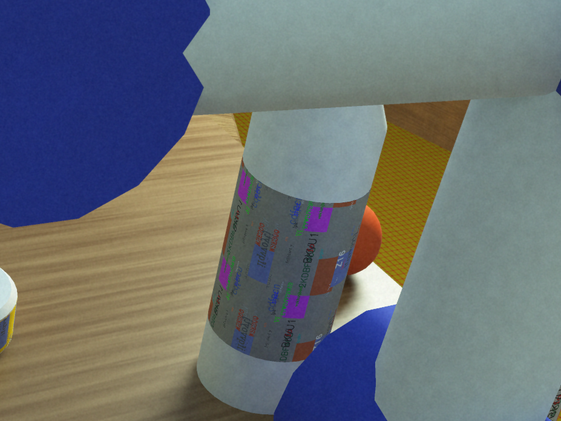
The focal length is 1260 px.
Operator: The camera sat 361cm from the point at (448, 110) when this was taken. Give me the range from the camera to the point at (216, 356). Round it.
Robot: 86cm
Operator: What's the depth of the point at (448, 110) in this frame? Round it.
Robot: 361cm
